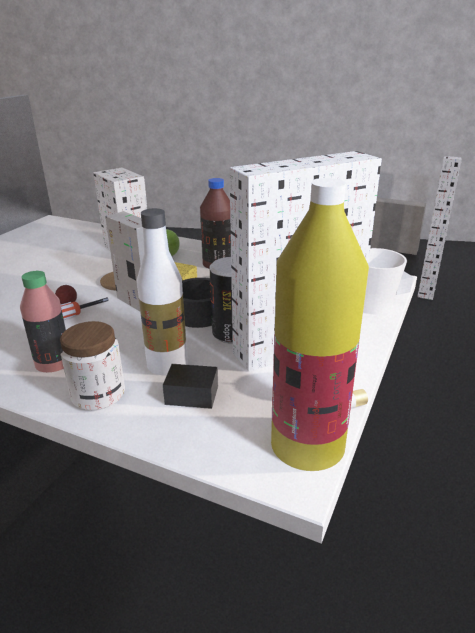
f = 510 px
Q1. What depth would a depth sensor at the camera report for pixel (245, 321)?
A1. Around 27 inches.

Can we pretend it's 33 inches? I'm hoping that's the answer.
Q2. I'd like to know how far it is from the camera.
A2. Around 27 inches.

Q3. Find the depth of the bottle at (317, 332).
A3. Around 19 inches.

